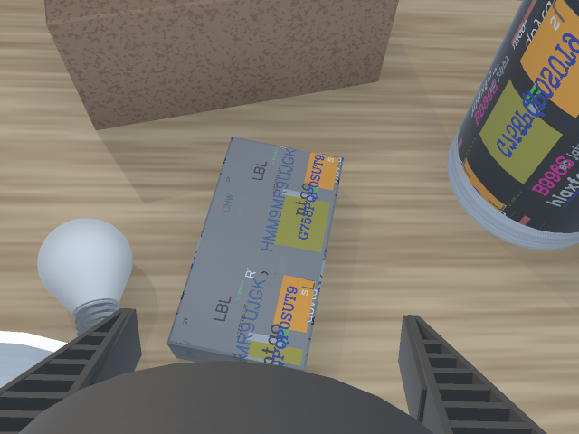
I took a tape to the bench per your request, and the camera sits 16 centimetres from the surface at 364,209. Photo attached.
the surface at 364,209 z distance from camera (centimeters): 16
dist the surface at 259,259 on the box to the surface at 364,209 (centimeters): 4.1
